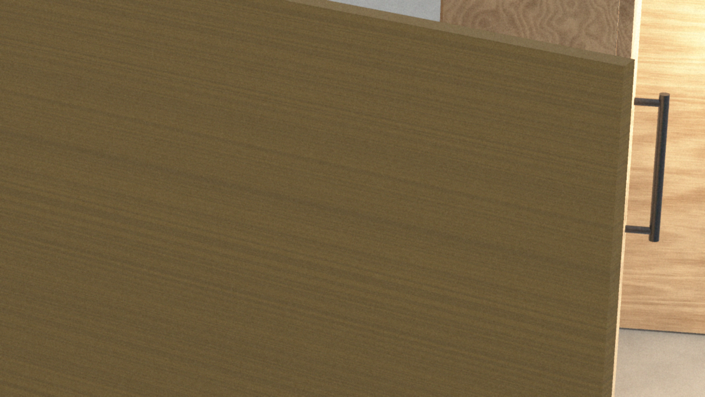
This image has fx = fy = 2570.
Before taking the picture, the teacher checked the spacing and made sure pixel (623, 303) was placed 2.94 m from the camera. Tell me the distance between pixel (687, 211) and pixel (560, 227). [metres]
0.89 m

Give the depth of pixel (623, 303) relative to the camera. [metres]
I'll go with the given 2.94 m.

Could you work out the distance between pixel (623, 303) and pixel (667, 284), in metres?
Straight line: 0.06 m.

